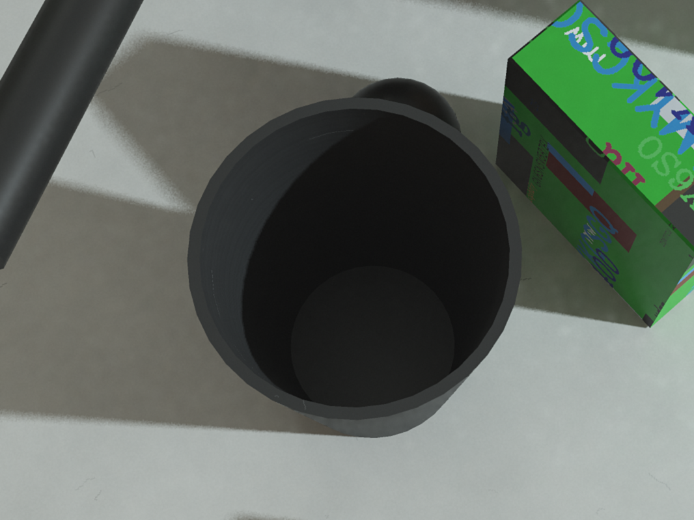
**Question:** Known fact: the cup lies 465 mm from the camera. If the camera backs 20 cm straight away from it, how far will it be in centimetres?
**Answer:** 66.5 cm

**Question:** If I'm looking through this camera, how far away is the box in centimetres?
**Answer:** Approximately 38.9 cm

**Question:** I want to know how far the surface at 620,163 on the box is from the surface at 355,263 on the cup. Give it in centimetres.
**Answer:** Approximately 10.9 cm

